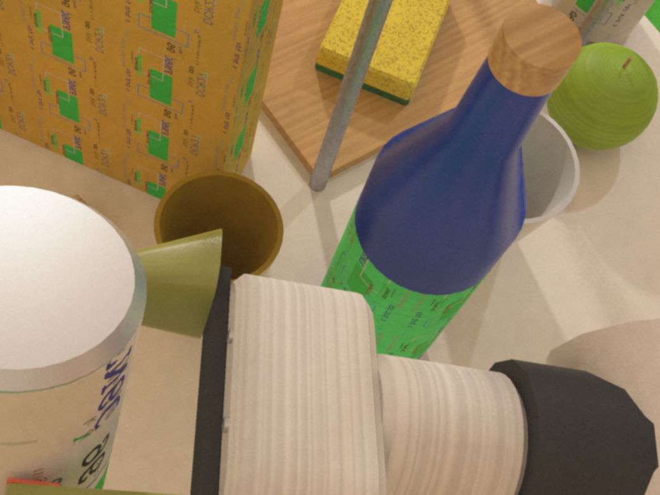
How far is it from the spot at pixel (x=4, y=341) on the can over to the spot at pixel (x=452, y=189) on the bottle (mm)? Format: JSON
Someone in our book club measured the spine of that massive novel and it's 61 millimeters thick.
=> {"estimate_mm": 219}
